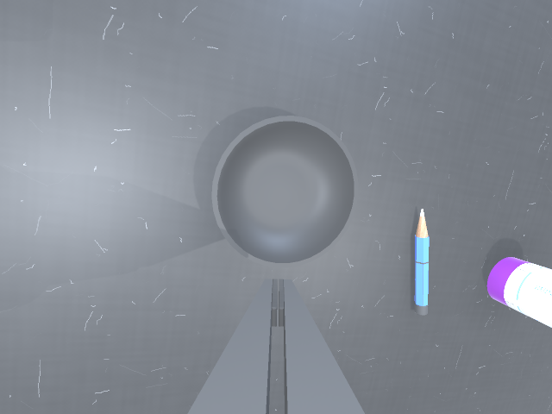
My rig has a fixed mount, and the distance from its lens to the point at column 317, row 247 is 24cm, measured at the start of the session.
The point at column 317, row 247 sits 24cm from the camera.
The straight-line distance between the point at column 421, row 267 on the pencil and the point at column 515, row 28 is 28.3cm.
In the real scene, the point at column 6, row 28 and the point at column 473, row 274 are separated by 51.7cm, point to point.
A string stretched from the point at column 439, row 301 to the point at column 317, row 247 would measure 20.8cm.
